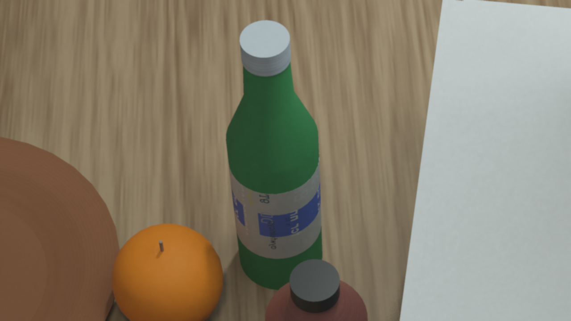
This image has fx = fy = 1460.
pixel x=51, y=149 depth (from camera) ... 44.1 inches.
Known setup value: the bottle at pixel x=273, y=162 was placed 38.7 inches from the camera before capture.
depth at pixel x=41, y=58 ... 49.5 inches.
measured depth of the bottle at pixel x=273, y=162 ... 38.7 inches.
